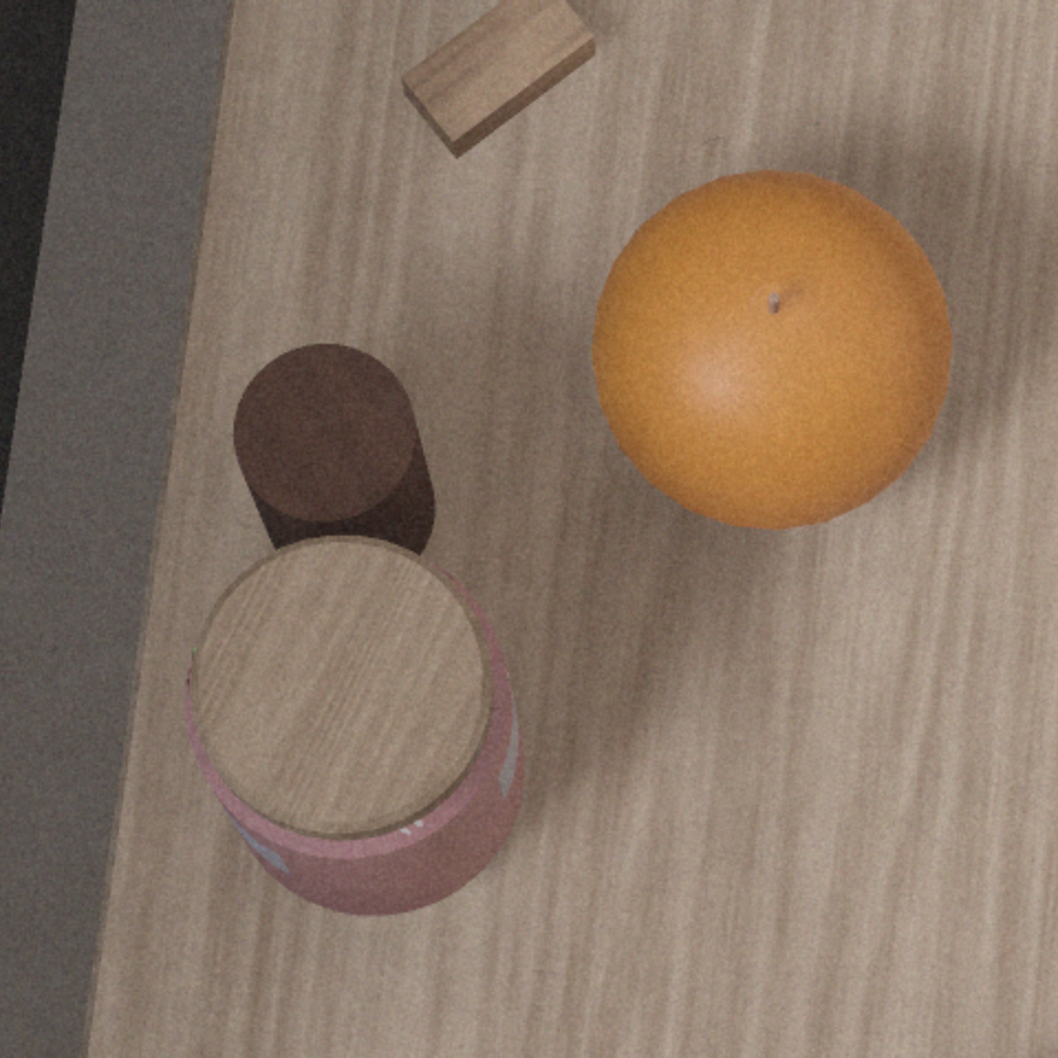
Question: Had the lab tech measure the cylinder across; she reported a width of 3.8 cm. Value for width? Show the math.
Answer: Physical span ≈ 3.8 cm (as stated)
Answer: 3.8 cm
